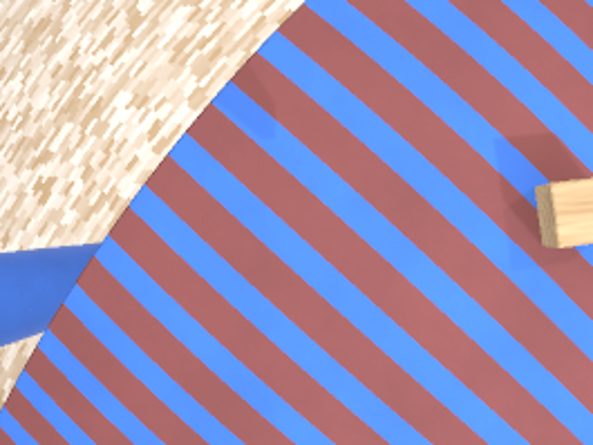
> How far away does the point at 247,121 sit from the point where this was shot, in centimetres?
29.5
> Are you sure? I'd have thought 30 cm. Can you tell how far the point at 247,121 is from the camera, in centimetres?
29.5
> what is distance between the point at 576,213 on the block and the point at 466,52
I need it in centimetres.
10.5
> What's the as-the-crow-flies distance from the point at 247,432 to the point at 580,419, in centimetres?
19.2
